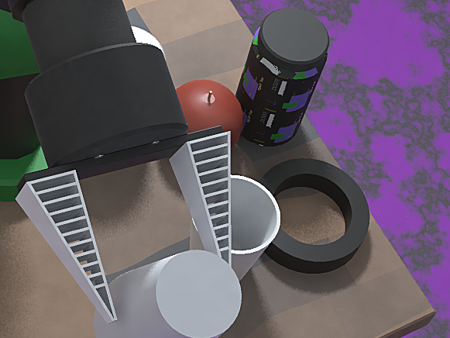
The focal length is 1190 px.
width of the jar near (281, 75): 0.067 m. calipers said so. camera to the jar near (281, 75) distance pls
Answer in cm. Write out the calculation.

Actual span ~ 6.7 cm (from the question)
Endpoints: (245, 65), (314, 89)
Span in the image = sqrt((314 - 245)**2 + (89 - 65)**2) = 73 px
Distance = focal length * actual span / span in the image = 1190 * 6.7 / 73 = 109.2 cm
